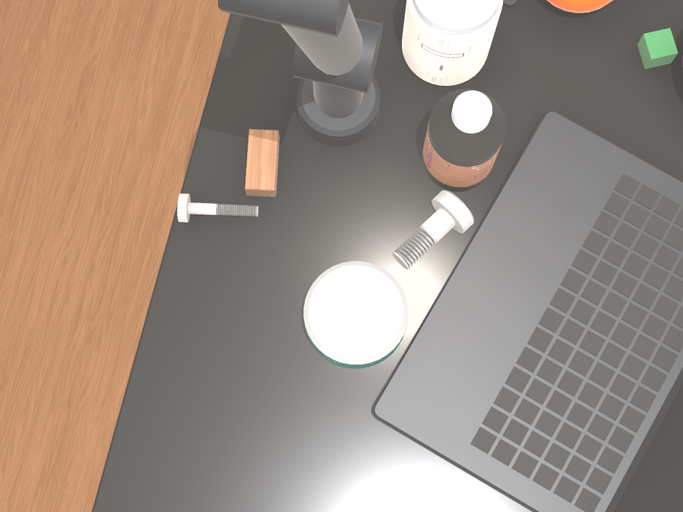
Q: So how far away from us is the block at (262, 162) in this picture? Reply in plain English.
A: Seen from the camera, the block at (262, 162) lies at a depth of 1.039 metres.
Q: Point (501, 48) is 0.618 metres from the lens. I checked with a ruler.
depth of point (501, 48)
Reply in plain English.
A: The camera is separated from point (501, 48) by 0.618 metres.
